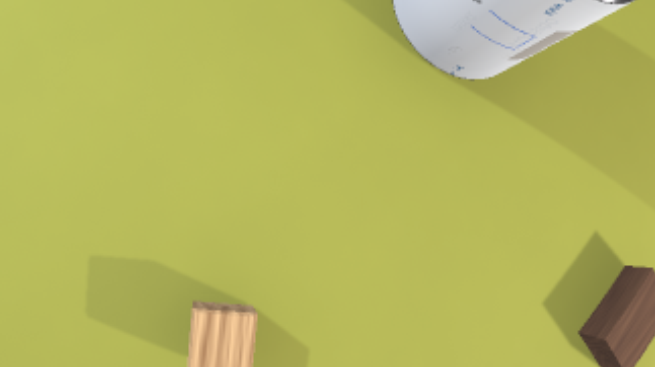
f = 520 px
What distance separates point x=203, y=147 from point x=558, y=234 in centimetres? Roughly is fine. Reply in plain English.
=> 19 cm
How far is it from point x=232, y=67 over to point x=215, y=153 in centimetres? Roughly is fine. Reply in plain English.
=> Around 4 cm, point to point.
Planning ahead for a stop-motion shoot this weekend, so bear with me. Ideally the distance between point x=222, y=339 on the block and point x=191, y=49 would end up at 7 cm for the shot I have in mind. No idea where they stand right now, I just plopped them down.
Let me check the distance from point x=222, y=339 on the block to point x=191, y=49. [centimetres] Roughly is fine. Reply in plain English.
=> Approximately 13 cm.
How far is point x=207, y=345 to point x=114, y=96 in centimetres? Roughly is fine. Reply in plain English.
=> ~12 cm
